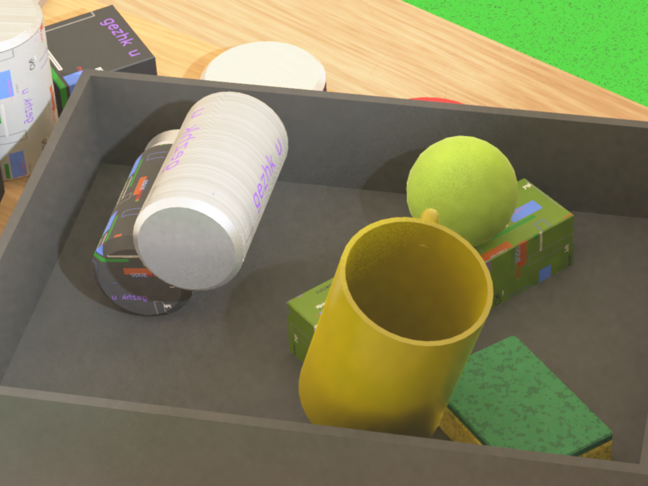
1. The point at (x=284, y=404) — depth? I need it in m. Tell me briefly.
1.38 m, roughly.
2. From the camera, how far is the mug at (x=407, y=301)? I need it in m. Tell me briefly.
1.32 m.
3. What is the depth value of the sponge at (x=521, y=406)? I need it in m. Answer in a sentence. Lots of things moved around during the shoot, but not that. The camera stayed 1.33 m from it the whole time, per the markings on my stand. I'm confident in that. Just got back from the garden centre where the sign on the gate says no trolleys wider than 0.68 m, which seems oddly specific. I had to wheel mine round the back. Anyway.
It's 1.33 m away.
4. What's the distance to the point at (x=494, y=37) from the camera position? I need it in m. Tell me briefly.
2.99 m.
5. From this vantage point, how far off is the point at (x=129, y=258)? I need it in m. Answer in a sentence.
The camera is 1.41 m from the point at (x=129, y=258).
